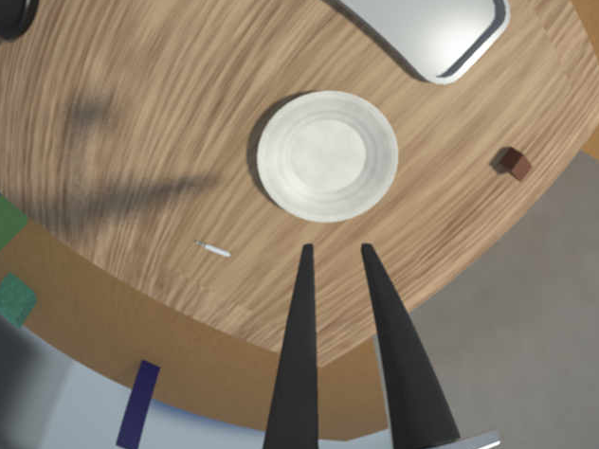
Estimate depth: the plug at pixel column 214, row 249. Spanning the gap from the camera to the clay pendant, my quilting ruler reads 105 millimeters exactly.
around 345 millimeters
